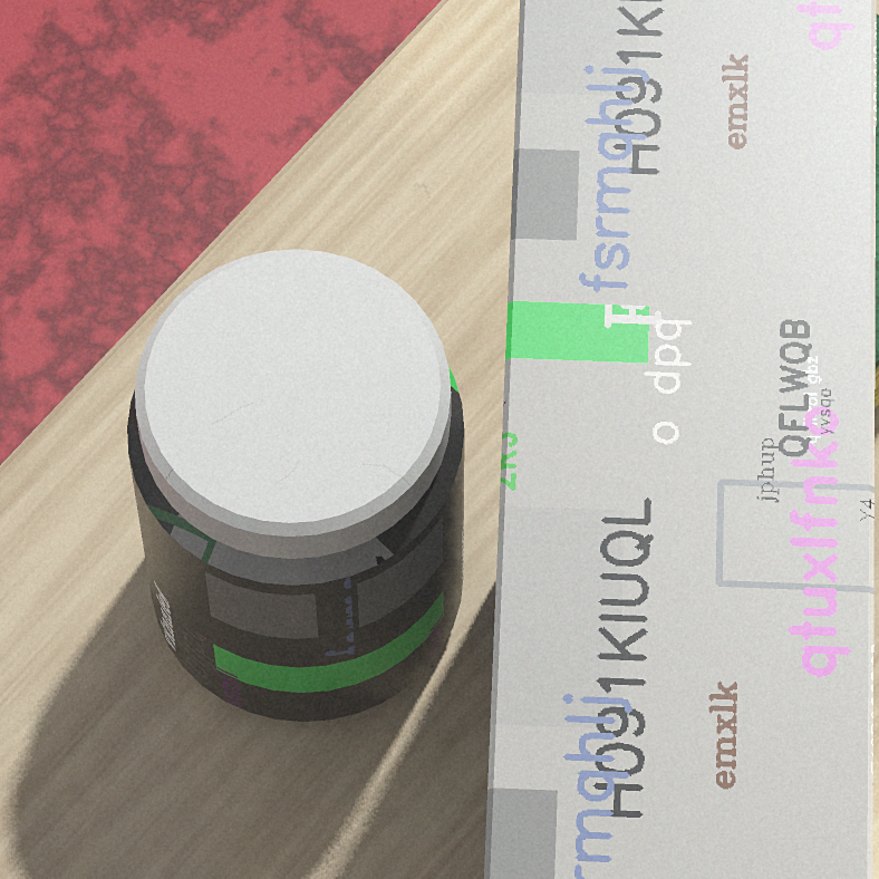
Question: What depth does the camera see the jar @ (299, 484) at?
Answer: The depth of the jar @ (299, 484) is 0.866 m.

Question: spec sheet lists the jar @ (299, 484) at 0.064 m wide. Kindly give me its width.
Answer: For the jar @ (299, 484), the width is 0.064 m.

